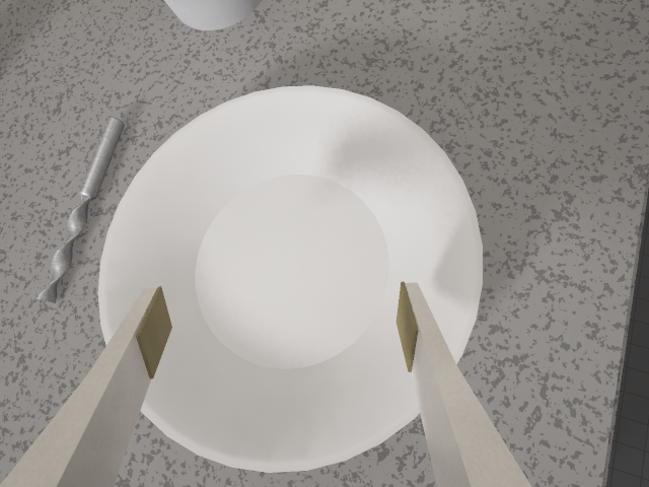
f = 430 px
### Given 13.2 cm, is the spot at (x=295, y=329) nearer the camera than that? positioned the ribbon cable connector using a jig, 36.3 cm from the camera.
no

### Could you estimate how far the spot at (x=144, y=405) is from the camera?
Roughly 15.1 cm from the viewpoint.

